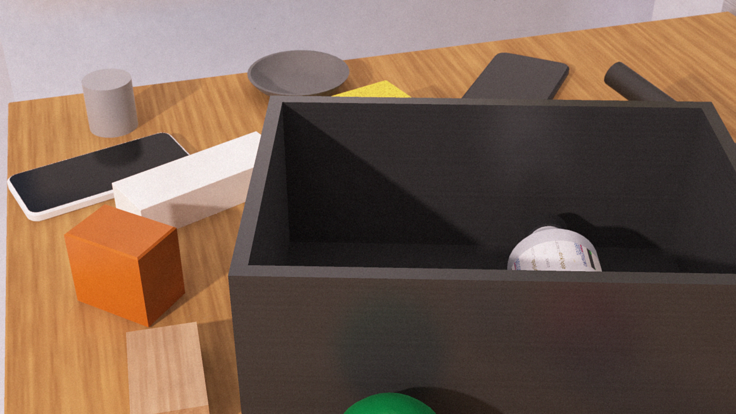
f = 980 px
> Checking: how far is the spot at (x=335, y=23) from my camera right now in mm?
1163 millimeters
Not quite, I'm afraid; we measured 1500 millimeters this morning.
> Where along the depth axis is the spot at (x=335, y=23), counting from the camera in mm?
1500 millimeters
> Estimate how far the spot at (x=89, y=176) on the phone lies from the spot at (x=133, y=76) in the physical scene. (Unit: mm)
460 millimeters
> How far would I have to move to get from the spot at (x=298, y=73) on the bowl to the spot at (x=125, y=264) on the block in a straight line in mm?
490 millimeters
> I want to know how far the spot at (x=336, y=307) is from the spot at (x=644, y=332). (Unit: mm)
211 millimeters
